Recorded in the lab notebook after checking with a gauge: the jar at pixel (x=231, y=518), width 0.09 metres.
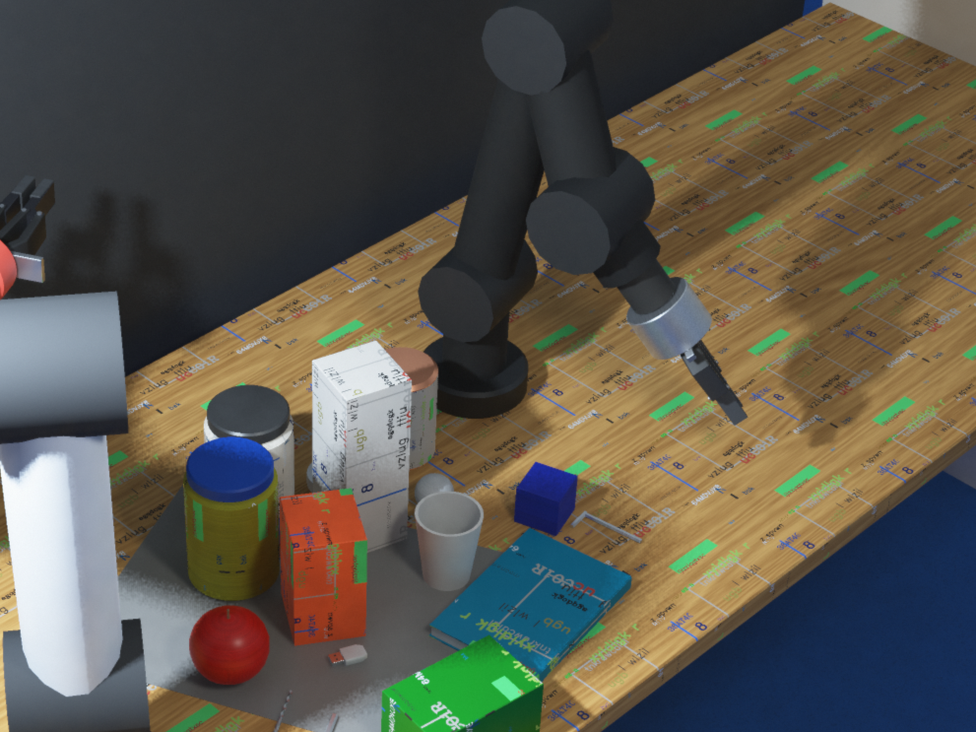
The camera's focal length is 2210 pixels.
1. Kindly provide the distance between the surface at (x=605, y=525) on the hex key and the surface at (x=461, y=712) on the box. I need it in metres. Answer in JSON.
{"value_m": 0.38}
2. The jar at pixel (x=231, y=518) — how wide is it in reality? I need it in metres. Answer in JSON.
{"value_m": 0.09}
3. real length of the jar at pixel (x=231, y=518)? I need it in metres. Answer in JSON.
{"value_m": 0.16}
